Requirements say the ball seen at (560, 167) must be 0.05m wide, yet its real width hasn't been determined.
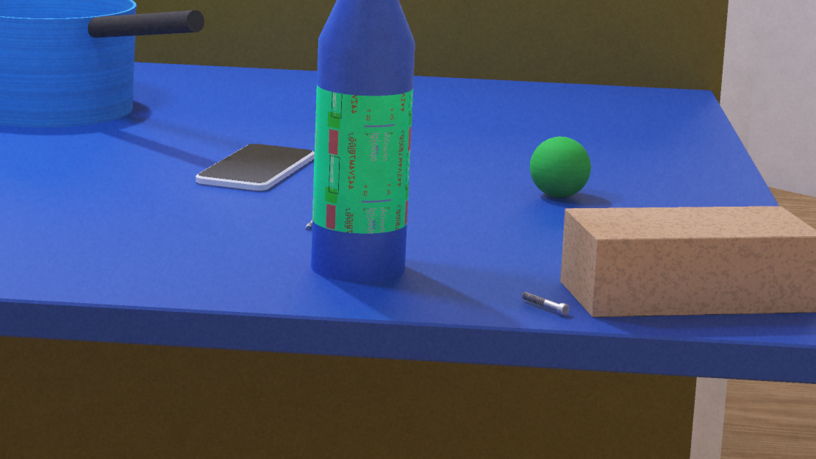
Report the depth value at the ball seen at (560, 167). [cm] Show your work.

Actual size: about 5.5 cm
Endpoints: (530, 167), (590, 167)
Apparent size = 590 - 530 = 60 px
Focal length: about 1860 px
Depth = focal length * actual size / apparent size = 1860 * 5.5 / 60 = 170.5 cm
